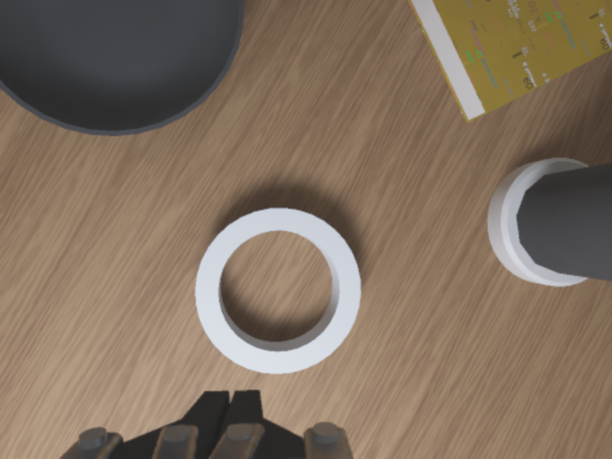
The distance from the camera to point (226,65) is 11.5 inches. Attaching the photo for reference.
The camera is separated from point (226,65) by 11.5 inches.
